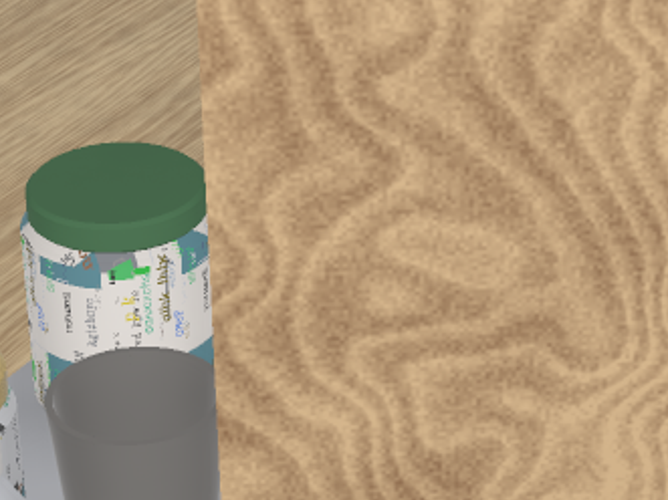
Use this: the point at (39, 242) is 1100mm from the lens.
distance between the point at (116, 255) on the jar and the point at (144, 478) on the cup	165mm
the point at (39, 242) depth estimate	1100mm
